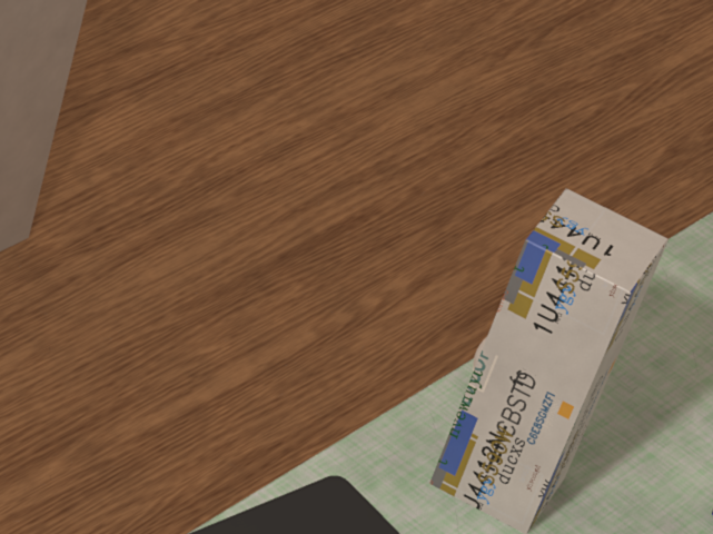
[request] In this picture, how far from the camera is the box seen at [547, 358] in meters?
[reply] 1.85 m
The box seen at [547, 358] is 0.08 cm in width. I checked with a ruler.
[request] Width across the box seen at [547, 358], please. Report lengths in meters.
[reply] That 0.08 cm doesn't fit this picture. I'd estimate 0.08 m.
